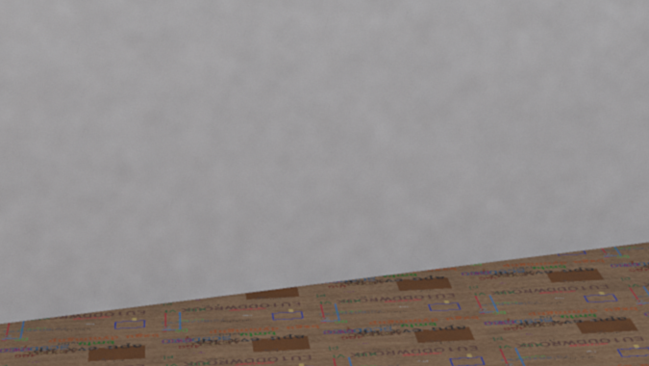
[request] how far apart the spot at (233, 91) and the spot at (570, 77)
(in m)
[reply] ~0.64 m
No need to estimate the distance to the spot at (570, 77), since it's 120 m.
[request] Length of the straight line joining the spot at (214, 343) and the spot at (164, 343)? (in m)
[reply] My estimate is 0.08 m.
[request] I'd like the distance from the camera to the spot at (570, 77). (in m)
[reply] I think there's been a mix-up: it looks like 3.85 m, not 120 m.
